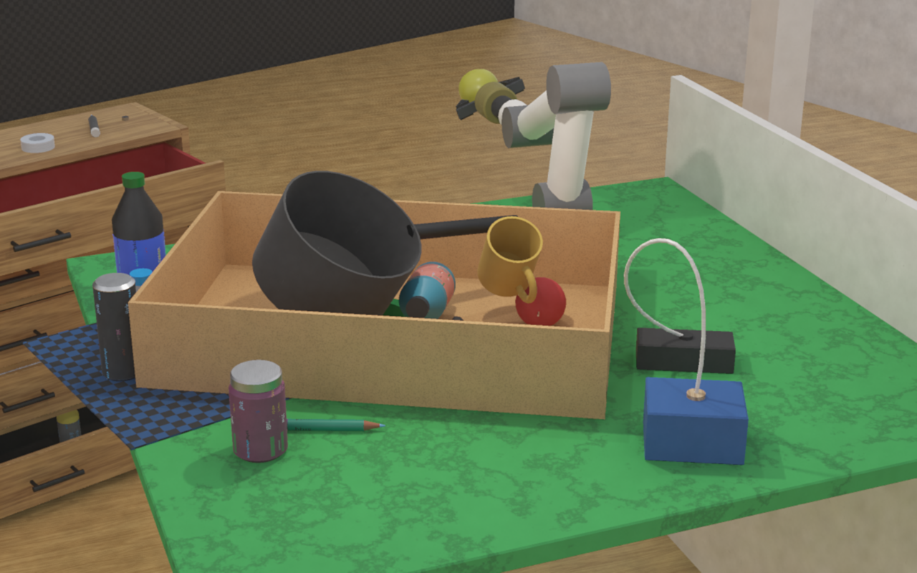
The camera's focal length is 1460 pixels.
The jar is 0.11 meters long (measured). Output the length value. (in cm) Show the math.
Actual size ≈ 11.0 cm (your figure)
So the length is 11.0 cm.
